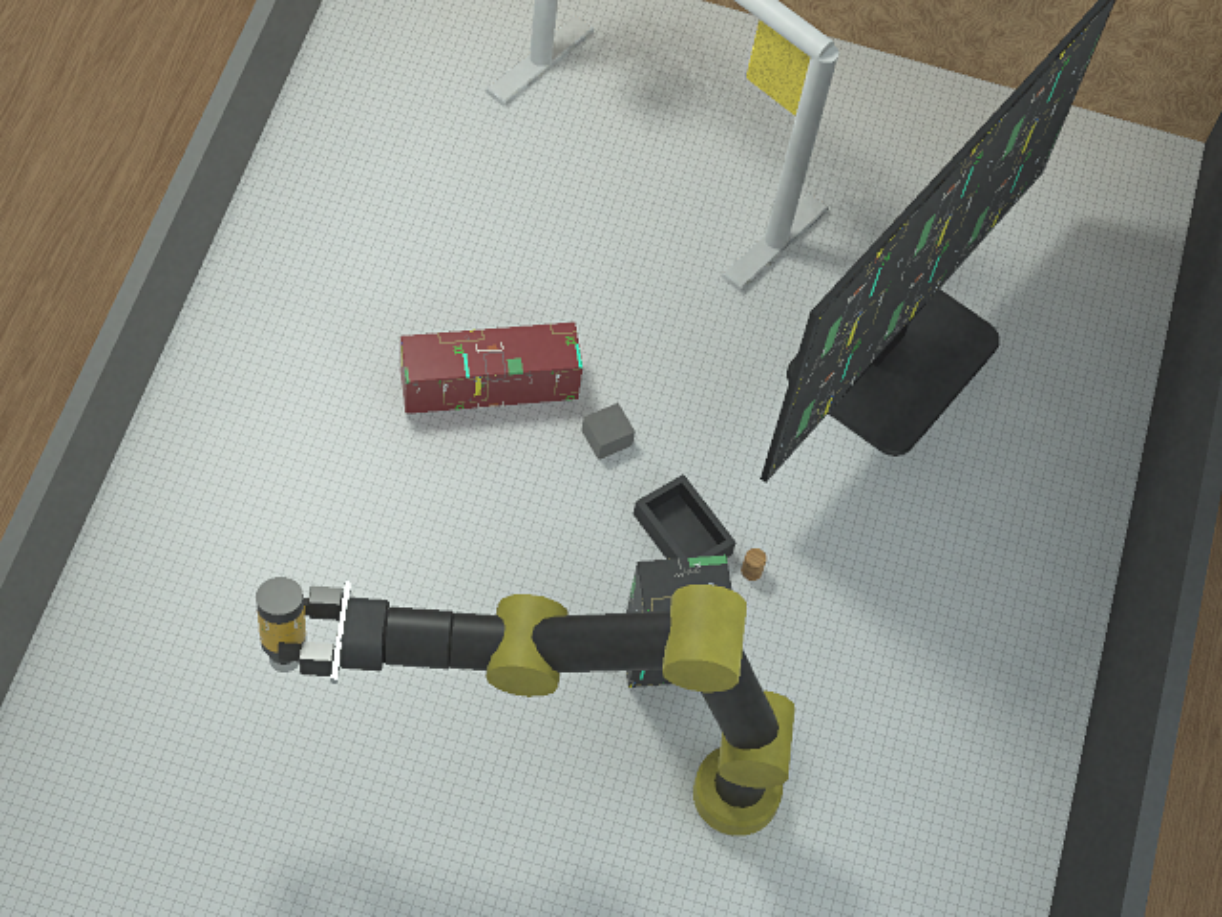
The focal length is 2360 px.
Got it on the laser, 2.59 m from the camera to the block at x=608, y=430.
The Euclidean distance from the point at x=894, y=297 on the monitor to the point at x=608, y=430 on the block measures 0.35 m.
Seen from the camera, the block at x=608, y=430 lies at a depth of 2.59 m.
